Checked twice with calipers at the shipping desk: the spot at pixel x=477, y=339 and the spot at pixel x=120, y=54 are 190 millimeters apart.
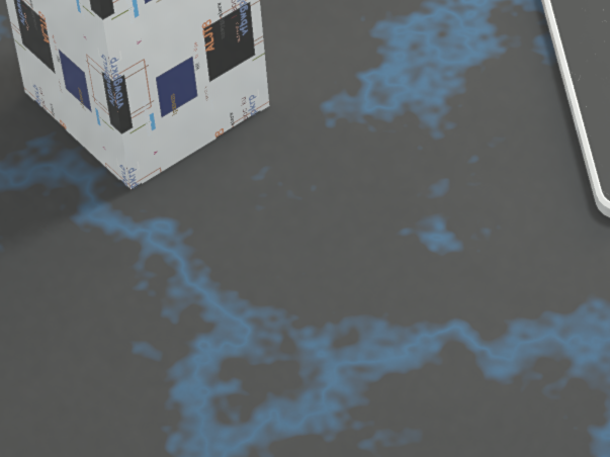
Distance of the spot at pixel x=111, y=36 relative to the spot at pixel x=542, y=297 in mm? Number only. 210
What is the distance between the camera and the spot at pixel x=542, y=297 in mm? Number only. 904
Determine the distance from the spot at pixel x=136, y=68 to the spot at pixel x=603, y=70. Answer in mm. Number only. 219
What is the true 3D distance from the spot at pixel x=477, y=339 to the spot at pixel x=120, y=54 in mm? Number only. 190
